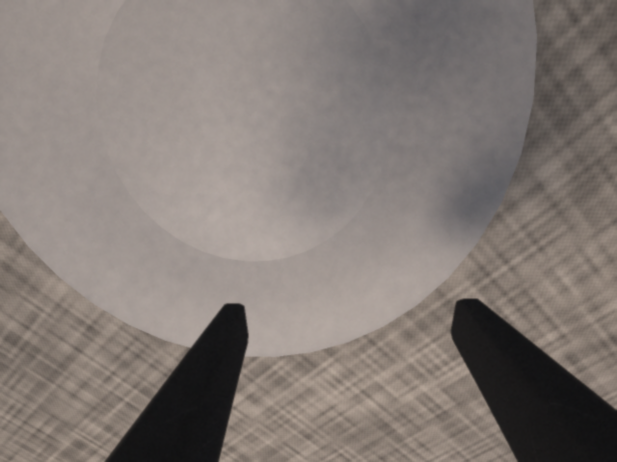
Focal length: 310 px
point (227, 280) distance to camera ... 172 mm
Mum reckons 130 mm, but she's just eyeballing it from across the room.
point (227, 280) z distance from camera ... 172 mm
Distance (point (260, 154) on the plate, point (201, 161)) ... 30 mm
